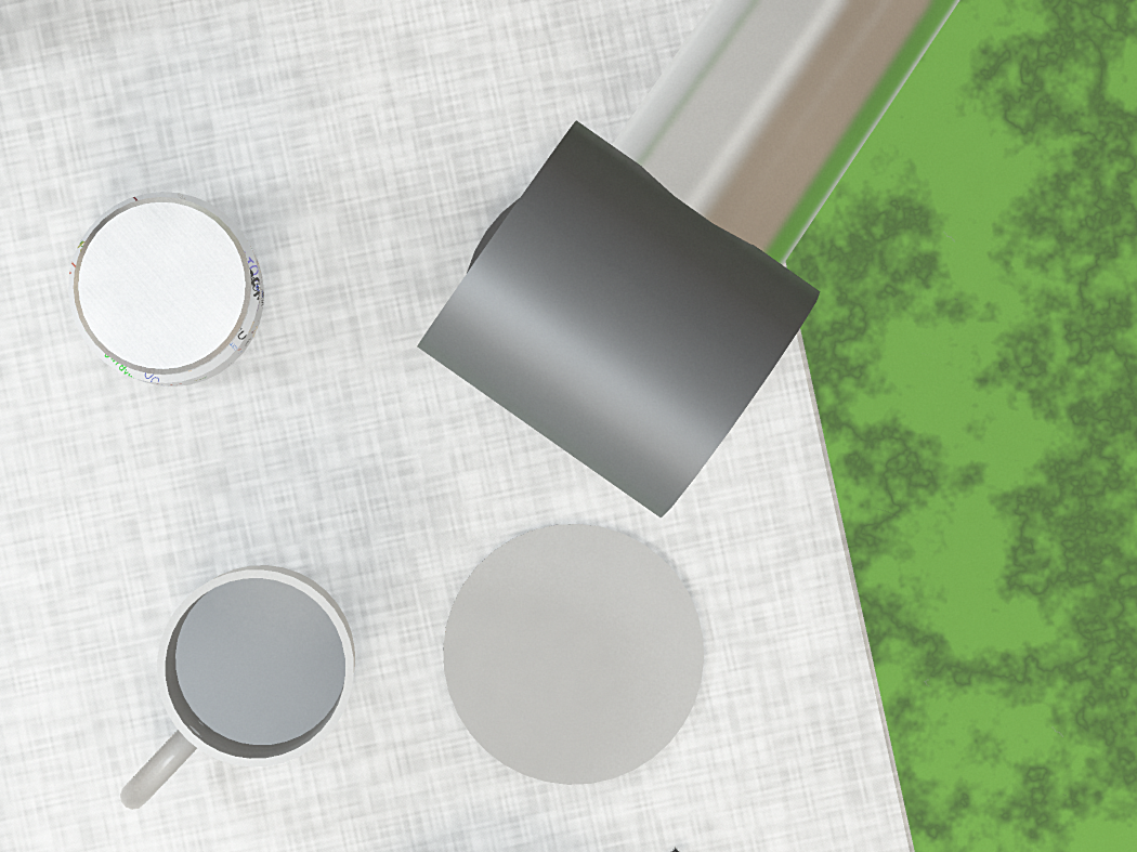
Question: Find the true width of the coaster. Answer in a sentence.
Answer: In reality, the coaster is 0.1 meters wide.

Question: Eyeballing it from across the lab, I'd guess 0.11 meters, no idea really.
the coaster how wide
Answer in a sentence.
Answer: The true width of the coaster is 0.1 meters.

